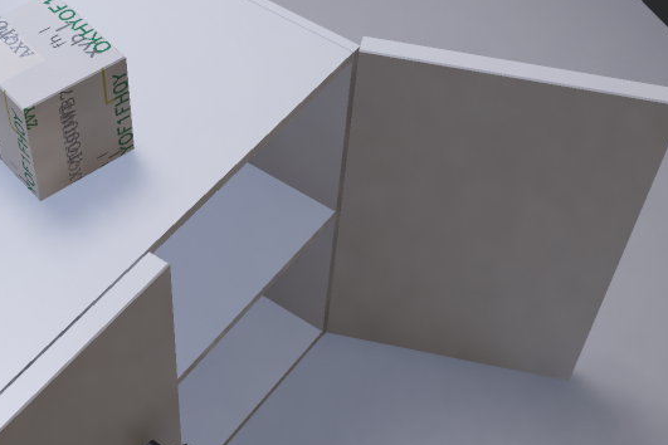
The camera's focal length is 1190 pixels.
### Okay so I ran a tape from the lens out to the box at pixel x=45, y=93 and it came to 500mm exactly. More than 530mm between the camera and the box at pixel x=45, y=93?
nope

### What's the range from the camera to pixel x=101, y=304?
~502mm

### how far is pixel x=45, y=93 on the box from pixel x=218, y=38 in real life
~138mm

